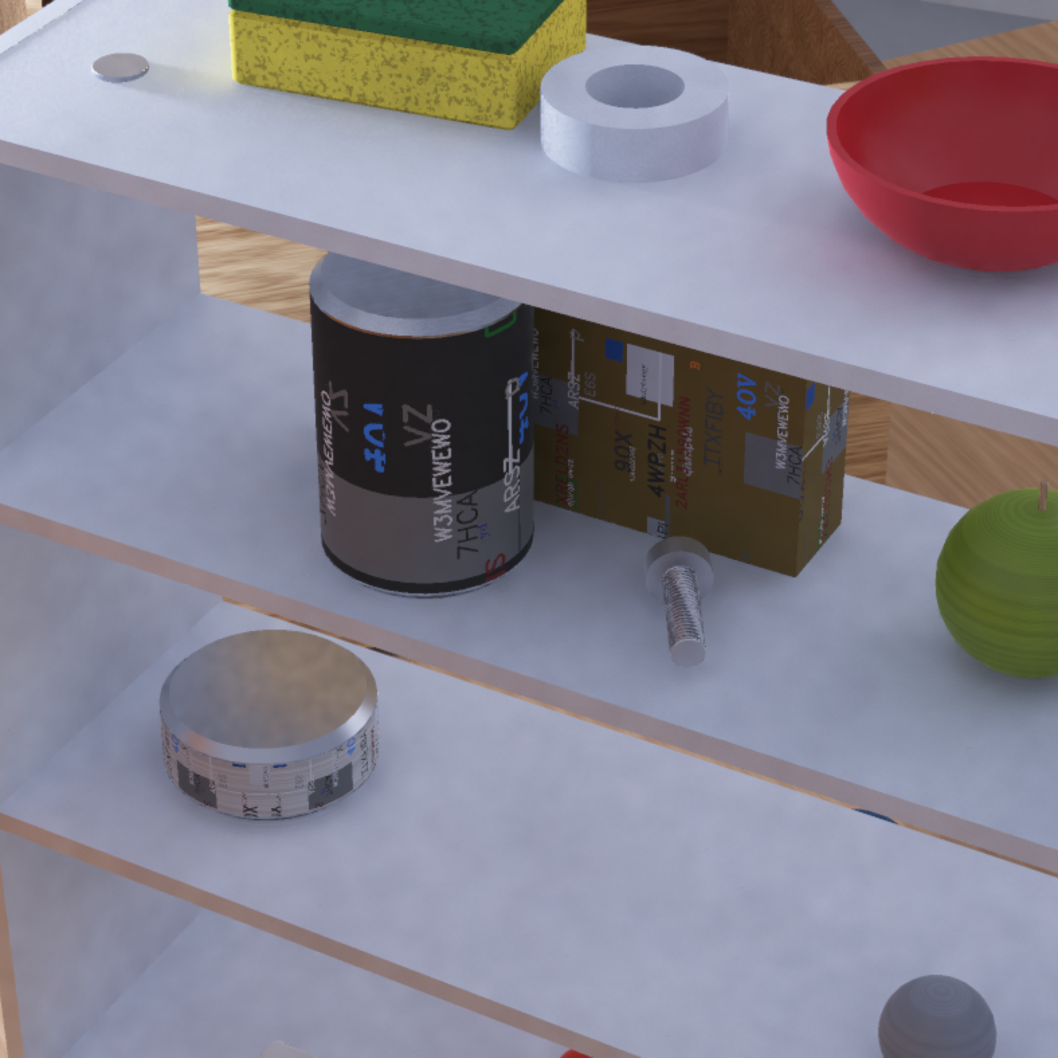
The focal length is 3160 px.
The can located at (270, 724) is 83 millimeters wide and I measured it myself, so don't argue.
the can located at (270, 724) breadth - 83 millimeters.
